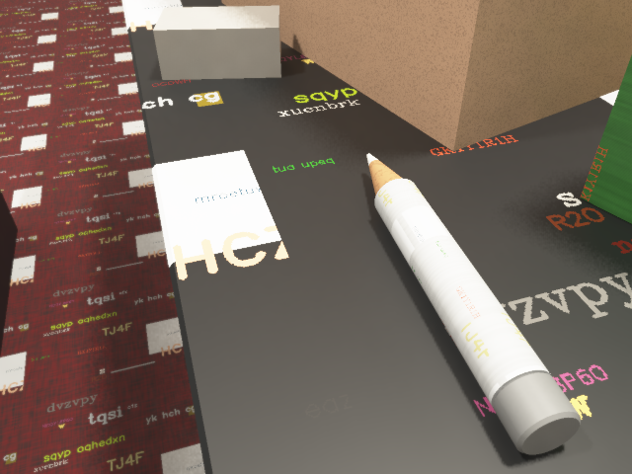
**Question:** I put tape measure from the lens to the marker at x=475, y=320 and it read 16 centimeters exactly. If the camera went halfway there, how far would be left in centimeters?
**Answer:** 8 centimeters

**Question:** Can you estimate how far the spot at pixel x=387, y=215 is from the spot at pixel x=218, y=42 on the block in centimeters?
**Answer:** 16.3 centimeters

